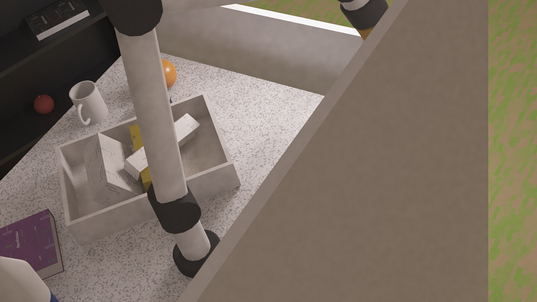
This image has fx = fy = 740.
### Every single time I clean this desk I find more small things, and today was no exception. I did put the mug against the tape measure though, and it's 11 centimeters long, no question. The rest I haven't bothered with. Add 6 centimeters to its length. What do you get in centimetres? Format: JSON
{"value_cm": 17}

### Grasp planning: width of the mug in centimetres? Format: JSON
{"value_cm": 7}

